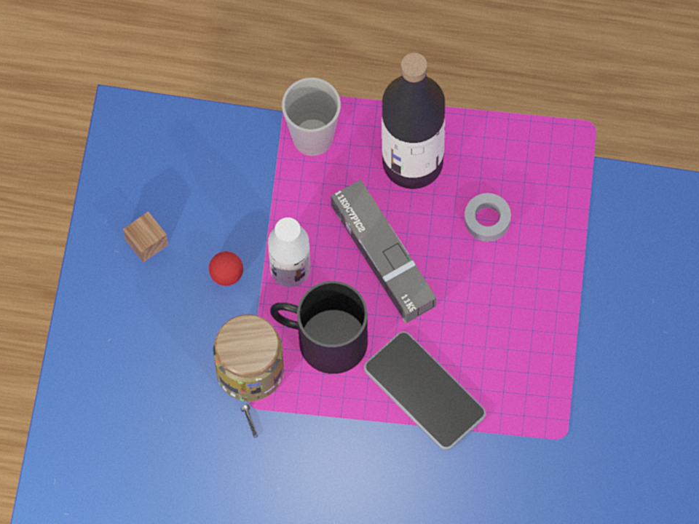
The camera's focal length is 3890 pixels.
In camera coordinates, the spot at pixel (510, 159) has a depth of 4.81 metres.
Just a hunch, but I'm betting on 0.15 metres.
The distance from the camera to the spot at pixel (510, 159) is 4.81 metres.
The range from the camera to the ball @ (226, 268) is 4.73 metres.
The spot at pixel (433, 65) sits 5.59 metres from the camera.
